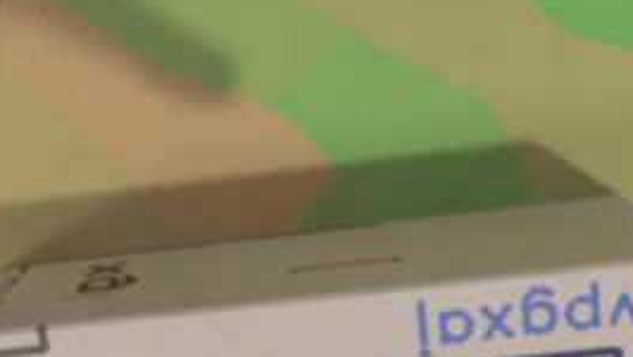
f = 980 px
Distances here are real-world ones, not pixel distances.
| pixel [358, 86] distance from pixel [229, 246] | 4 cm |
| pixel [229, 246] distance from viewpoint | 21 cm |
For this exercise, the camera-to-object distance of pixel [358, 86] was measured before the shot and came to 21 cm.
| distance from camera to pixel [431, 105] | 21 cm |
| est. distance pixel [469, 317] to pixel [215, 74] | 7 cm |
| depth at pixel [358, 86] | 21 cm |
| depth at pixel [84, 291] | 19 cm |
